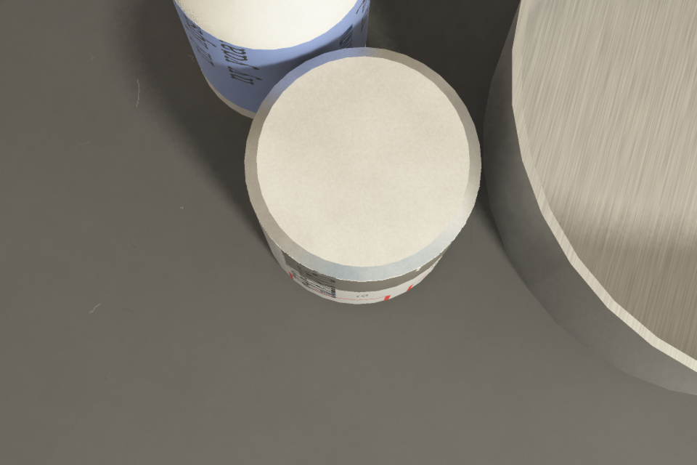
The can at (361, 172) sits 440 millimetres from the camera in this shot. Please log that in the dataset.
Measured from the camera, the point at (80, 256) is 548 millimetres away.
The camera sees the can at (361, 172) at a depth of 440 millimetres.
